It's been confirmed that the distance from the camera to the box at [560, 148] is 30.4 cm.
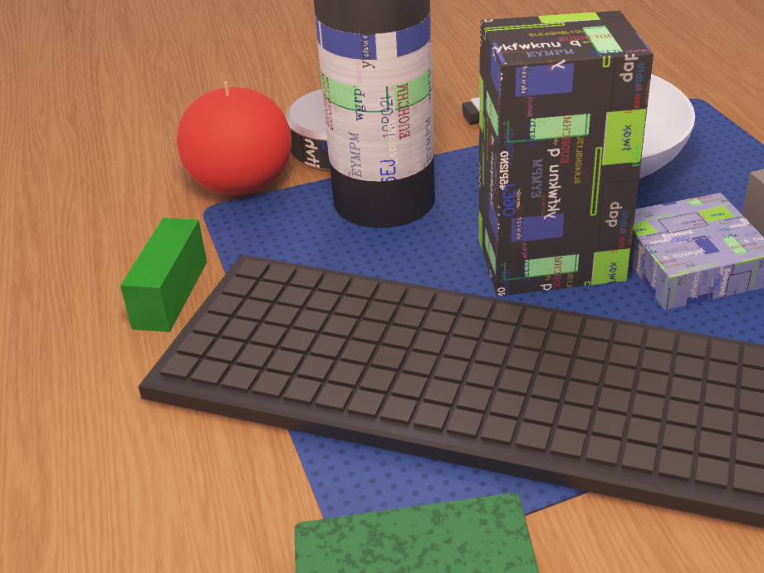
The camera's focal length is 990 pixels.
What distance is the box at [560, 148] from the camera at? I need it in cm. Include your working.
Depth ≈ 30.4 cm (given)
No estimate is needed, so the answer is 30.4 cm.
